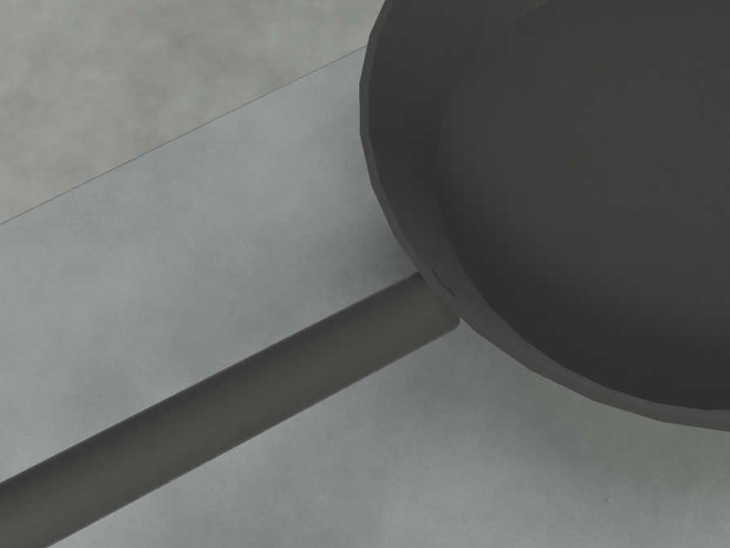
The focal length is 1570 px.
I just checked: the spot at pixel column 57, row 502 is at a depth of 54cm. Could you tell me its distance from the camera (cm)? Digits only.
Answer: 54
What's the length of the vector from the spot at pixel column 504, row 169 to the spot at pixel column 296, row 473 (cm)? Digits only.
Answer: 17.2
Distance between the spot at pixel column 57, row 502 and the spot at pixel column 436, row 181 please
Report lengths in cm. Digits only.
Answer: 24.6
